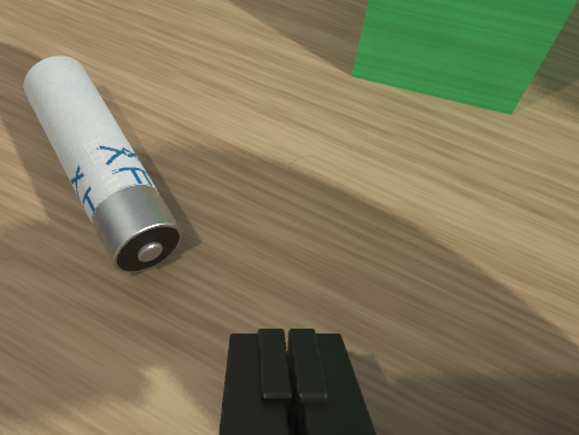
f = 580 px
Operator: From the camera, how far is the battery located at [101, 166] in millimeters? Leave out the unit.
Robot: 140
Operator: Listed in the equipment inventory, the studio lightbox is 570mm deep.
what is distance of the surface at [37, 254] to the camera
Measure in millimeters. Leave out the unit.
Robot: 146
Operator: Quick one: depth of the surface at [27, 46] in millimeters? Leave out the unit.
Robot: 186
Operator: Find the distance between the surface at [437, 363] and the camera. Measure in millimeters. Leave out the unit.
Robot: 139
